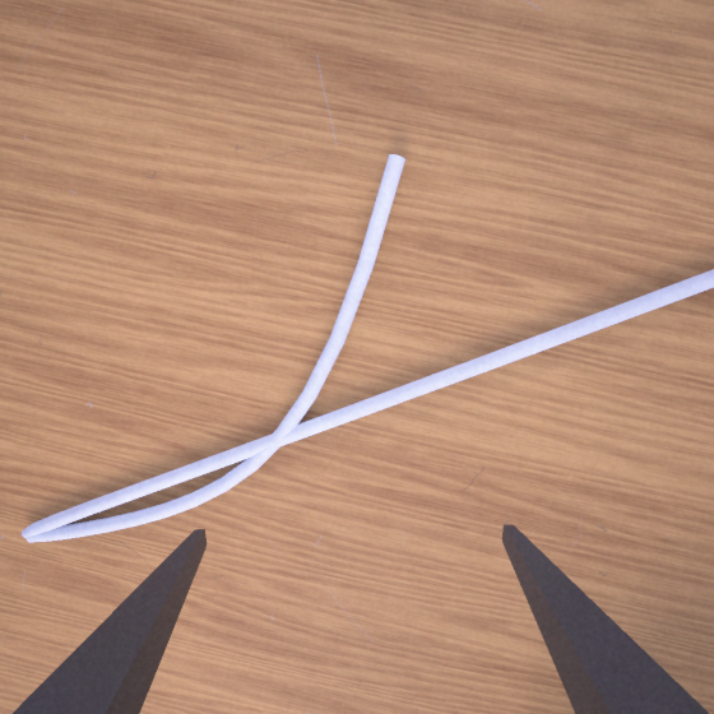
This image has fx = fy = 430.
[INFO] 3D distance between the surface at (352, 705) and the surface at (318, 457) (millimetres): 141
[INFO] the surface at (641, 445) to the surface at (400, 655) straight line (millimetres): 156
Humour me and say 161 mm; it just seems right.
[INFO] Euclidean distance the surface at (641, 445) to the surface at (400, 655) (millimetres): 156
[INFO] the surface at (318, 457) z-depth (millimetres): 200
